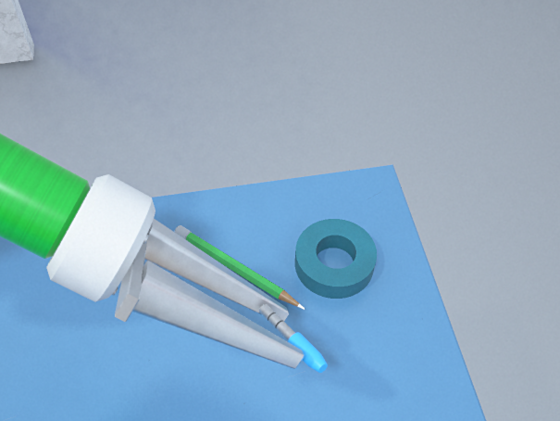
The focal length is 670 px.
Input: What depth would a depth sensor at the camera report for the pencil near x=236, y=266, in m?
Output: 0.537
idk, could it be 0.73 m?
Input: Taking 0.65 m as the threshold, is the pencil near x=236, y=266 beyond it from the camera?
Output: nope
